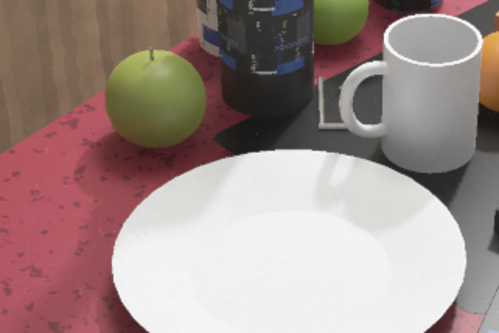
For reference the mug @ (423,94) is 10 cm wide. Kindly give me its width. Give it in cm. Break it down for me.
Physical span ~ 10.0 cm (your figure)
So the width is 10.0 cm.
